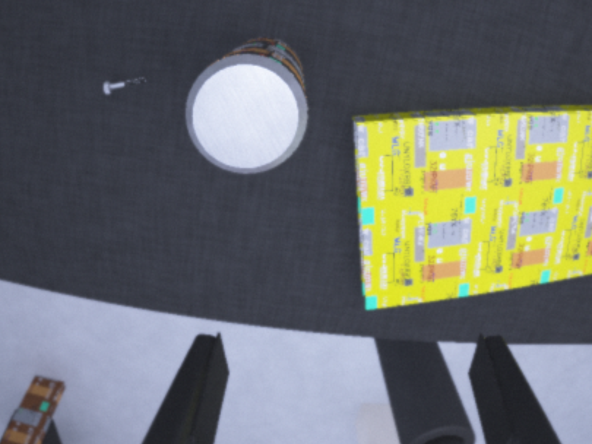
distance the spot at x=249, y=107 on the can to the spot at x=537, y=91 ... 24.7 centimeters
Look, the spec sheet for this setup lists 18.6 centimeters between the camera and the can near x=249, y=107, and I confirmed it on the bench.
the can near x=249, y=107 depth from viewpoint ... 18.6 centimeters
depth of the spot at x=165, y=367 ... 161.2 centimeters
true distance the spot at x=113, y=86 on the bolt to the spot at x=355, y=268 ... 23.9 centimeters
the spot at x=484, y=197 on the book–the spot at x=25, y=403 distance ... 185.3 centimeters
